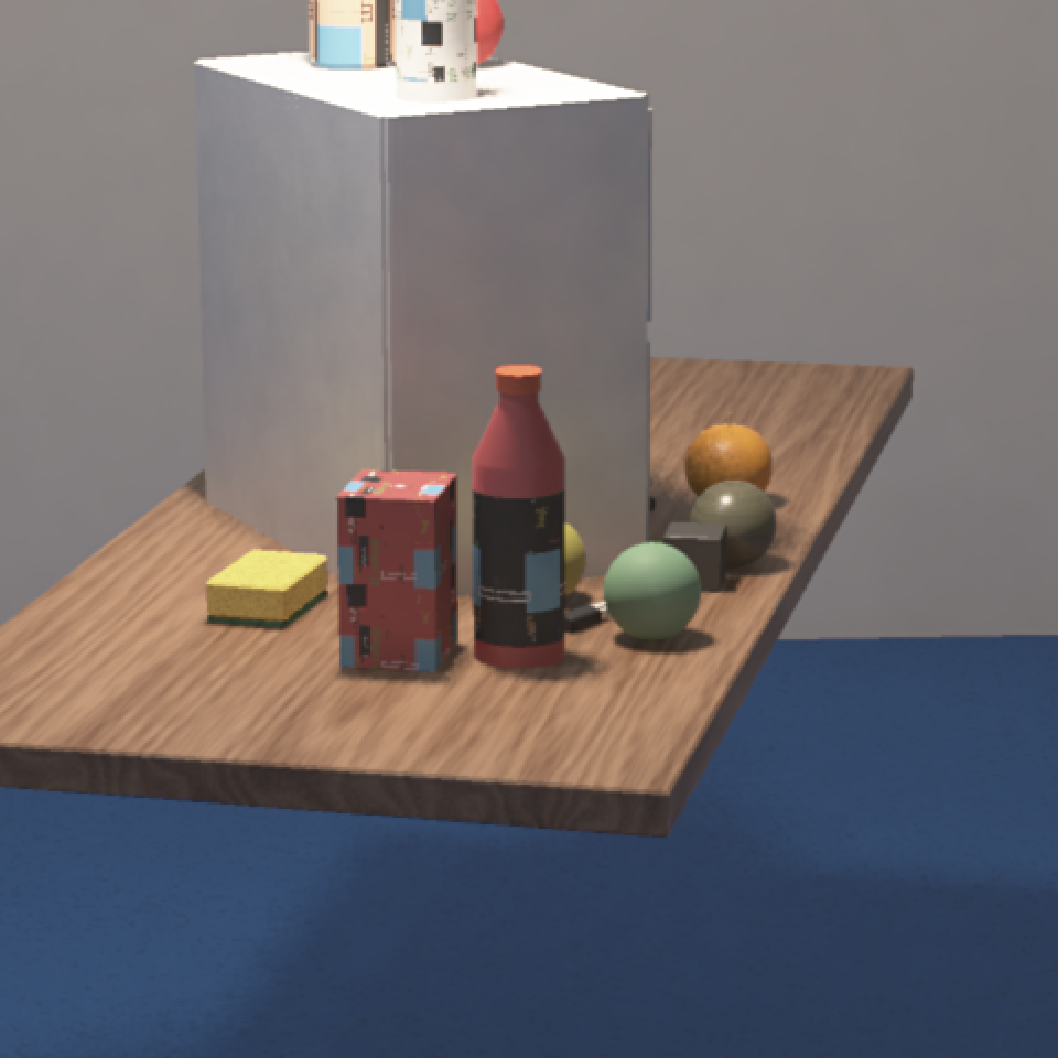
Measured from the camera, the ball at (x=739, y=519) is 263 cm away.
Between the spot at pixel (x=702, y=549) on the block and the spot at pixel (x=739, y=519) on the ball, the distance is 5 cm.
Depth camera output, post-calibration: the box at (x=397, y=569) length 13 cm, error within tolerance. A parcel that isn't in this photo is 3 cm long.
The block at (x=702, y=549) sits 254 cm from the camera.
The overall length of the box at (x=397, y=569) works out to 13 cm.
